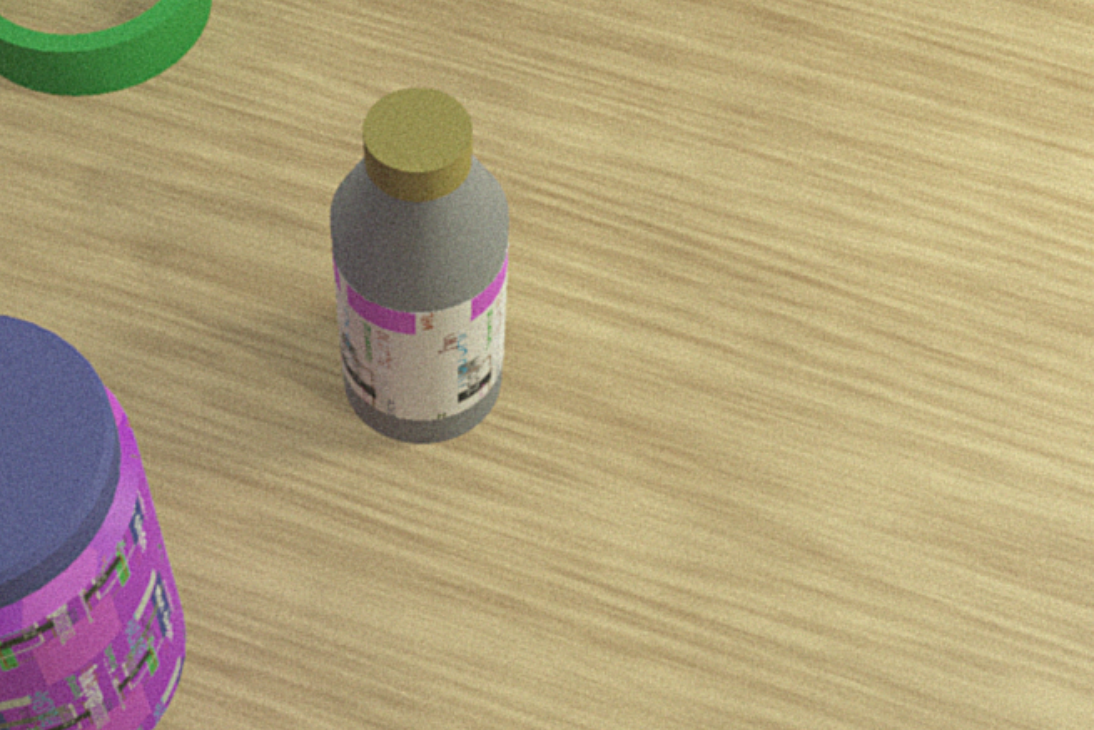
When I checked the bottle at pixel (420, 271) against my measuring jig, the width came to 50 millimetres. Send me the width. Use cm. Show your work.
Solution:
Actual size ≈ 5.0 cm (your figure)
There's nothing to calculate: the width is 5.0 cm.
